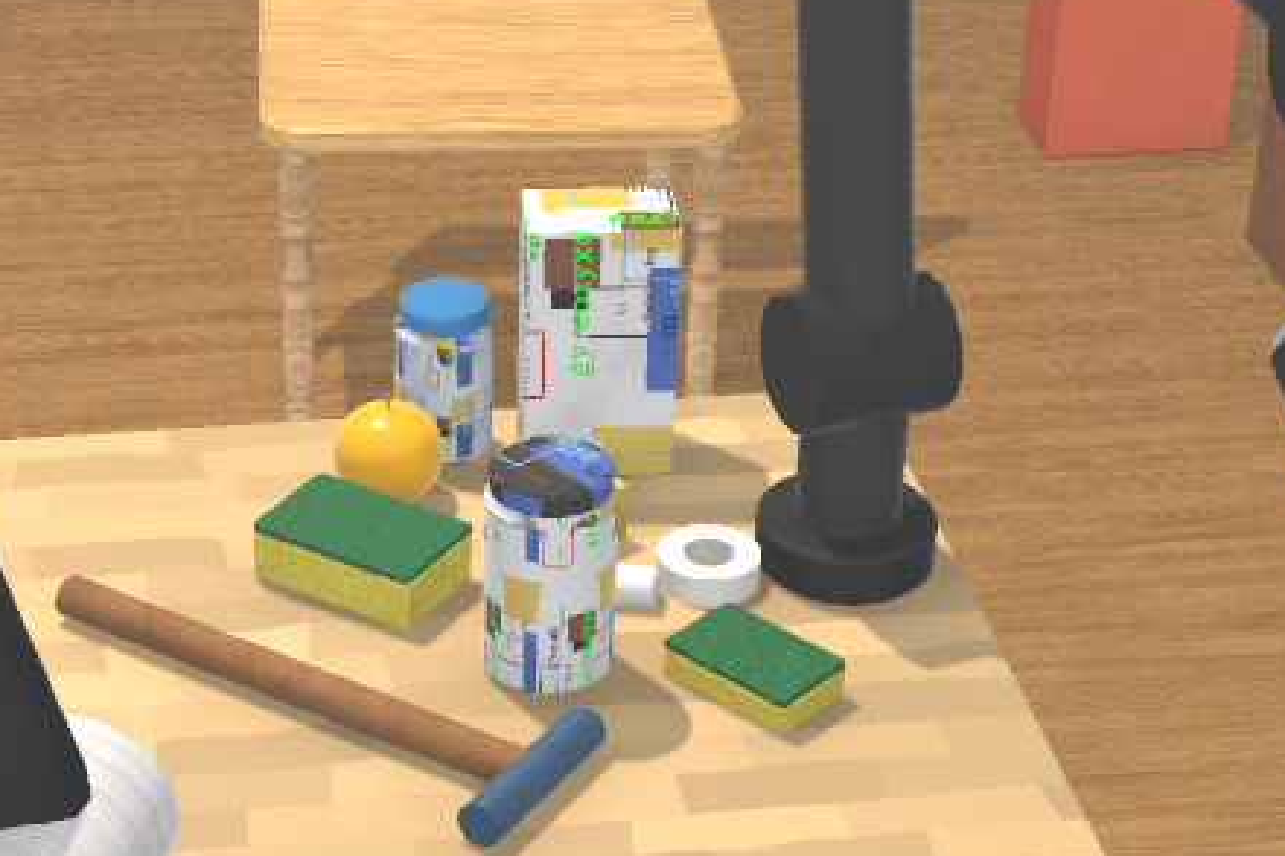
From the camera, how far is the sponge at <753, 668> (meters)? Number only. 1.82
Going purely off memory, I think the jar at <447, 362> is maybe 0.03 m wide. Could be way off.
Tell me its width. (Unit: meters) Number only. 0.06
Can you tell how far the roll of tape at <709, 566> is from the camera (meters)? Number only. 1.92
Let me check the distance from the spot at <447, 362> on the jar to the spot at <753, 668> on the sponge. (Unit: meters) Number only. 0.32
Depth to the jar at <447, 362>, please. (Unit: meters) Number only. 2.01
